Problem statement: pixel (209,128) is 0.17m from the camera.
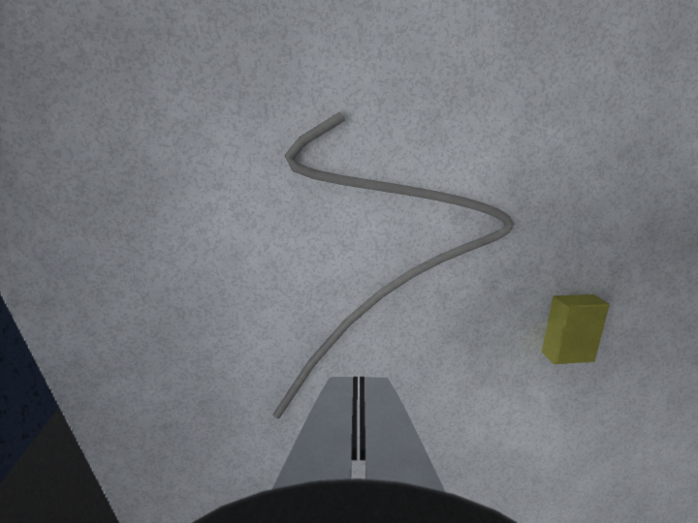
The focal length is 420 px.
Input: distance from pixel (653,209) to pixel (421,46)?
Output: Approx. 0.143m.
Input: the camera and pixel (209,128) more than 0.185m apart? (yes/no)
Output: No.
